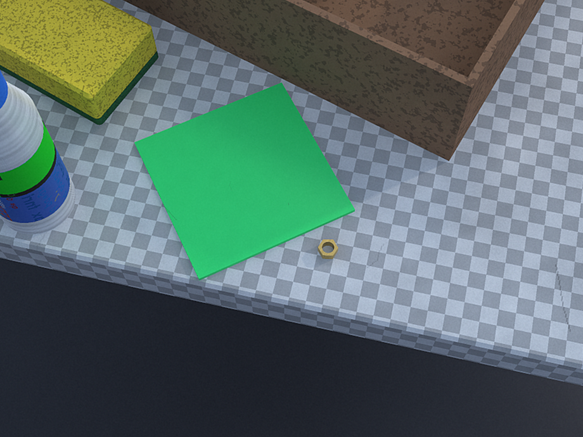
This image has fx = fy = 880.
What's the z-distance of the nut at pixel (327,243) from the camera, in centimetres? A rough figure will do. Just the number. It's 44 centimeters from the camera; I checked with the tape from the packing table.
44
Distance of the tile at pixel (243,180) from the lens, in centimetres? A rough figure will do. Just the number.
46
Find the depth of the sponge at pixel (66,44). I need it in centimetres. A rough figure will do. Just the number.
46
